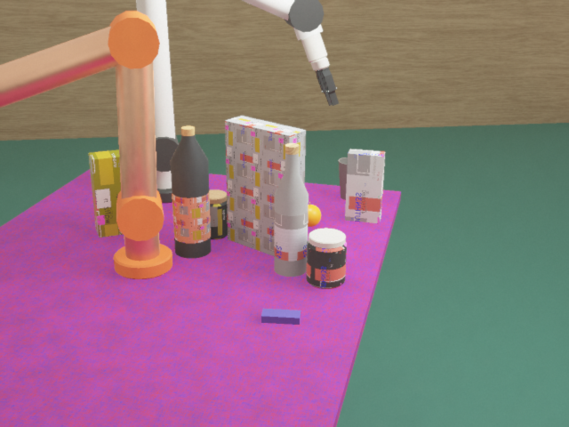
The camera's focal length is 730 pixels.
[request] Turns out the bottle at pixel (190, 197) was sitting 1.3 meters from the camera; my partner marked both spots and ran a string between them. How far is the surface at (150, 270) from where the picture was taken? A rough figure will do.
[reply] 1.3 meters
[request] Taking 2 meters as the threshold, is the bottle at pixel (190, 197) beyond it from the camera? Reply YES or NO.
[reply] NO
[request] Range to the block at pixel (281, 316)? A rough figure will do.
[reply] 1.1 meters
